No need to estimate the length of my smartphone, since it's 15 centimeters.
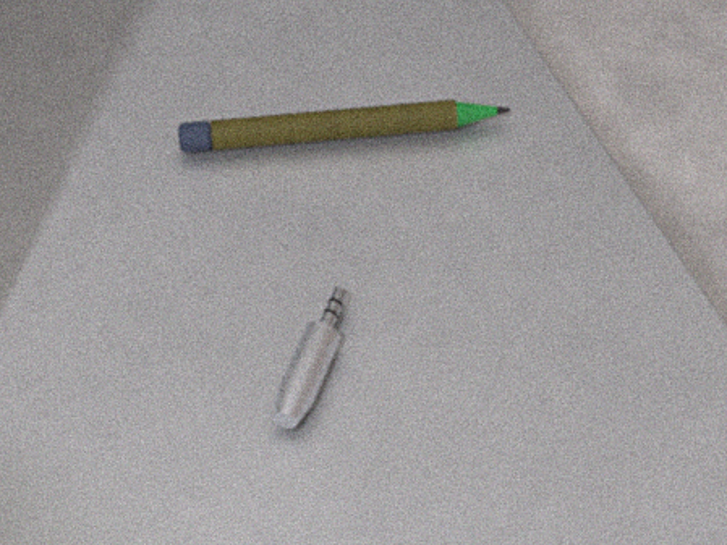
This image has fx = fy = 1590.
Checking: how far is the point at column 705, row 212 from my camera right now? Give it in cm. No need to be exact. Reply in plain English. It's 125 centimeters away.
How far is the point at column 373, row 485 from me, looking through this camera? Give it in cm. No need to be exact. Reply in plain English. The depth is 35 centimeters.
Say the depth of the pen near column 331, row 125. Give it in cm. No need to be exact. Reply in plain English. Roughly 41 centimeters from the viewpoint.
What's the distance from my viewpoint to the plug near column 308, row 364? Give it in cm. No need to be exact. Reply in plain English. Looks like 36 centimeters.
